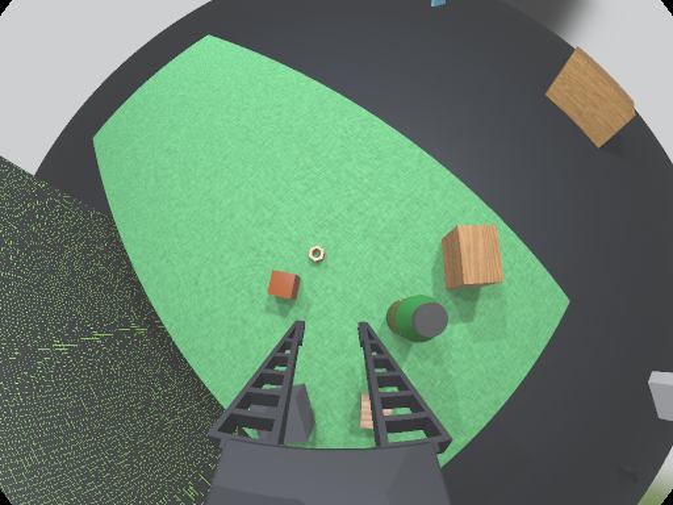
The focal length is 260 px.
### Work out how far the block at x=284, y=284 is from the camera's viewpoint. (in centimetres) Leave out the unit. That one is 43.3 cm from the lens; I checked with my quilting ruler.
43.3

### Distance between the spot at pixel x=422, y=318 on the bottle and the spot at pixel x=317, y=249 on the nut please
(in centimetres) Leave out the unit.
25.4

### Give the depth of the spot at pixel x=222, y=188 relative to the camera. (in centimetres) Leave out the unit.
53.8

